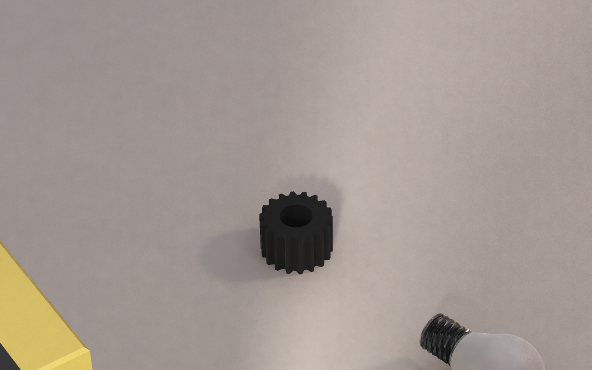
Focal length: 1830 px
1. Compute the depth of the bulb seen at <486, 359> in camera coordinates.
Maybe 23.3 in.
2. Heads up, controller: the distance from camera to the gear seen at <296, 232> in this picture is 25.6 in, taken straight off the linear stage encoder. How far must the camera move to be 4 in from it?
Going by the figure you gave, it's 21.6 in.
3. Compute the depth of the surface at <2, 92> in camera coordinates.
That's 29 in.
